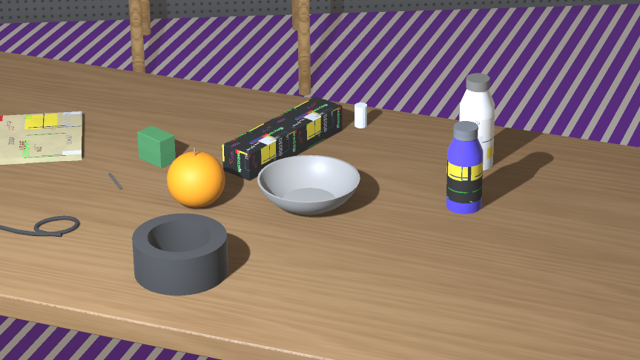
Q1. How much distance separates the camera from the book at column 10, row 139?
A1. The depth is 2.6 m.

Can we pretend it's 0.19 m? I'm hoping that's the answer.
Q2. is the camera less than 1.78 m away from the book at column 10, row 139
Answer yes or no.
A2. no

